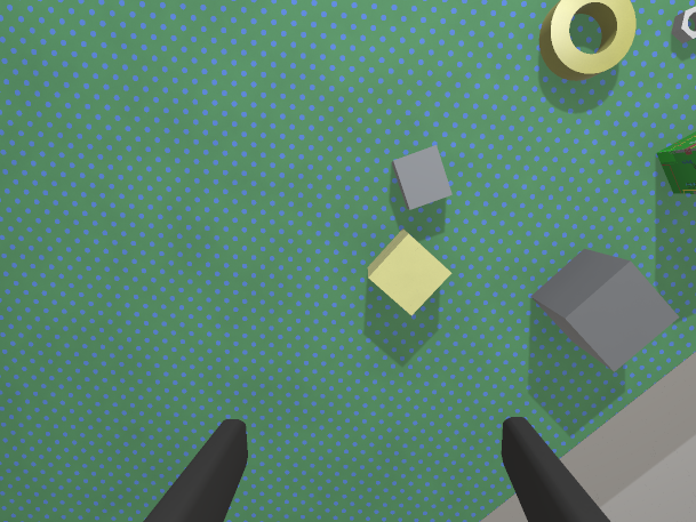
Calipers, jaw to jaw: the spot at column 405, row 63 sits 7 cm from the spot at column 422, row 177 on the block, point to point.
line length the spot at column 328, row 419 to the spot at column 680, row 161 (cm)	27
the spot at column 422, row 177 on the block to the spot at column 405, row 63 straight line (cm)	7
